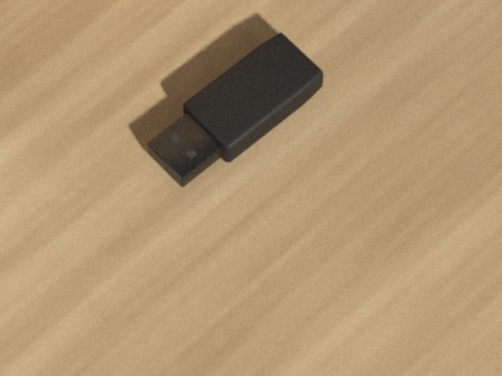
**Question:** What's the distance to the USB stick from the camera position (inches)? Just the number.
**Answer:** 17.4

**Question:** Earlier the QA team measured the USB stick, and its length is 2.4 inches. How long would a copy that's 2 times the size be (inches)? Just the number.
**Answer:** 4.8

